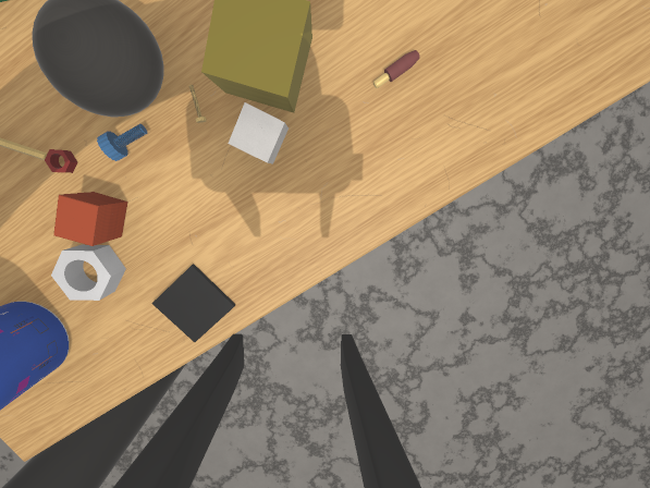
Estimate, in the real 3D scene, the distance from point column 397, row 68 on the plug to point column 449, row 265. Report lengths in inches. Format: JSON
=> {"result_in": 39.6}
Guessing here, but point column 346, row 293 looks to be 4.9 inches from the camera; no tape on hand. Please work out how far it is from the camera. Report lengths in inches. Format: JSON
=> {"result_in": 45.7}
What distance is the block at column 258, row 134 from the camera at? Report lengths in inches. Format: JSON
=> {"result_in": 8.7}
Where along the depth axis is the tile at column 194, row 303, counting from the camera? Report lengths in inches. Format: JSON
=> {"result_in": 10.6}
